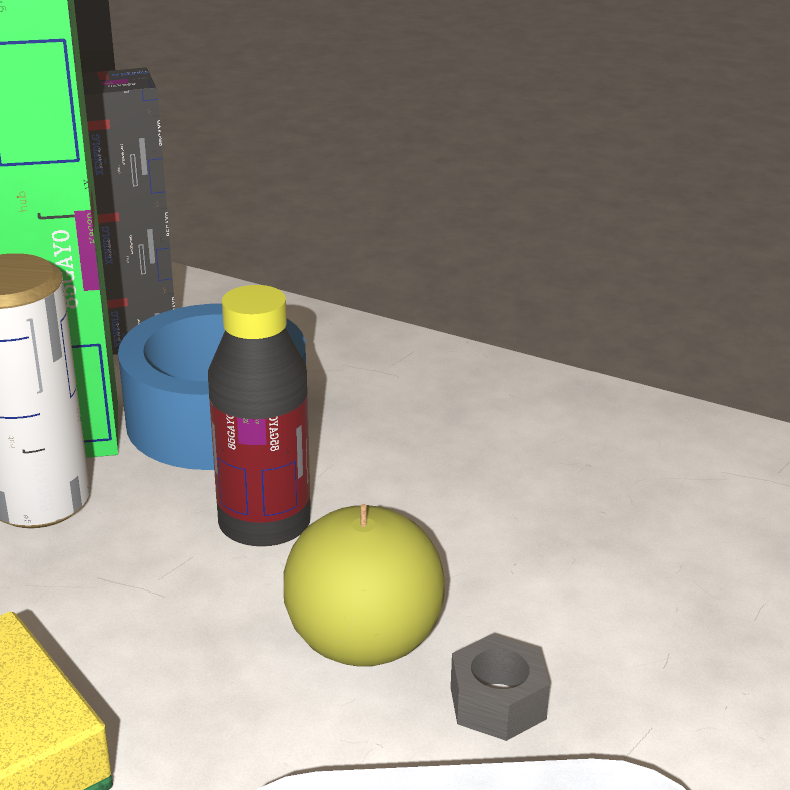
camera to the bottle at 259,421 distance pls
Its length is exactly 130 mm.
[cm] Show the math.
Real size ≈ 13.0 cm (as stated)
Edge pixels: (253, 284), (264, 545)
Apparent size = √((264 - 253)² + (545 - 284)²) = 261 px
Focal length ≈ 1380 px
Distance = focal length · real size / apparent size = 1380 · 13.0 / 261 = 68.7 cm
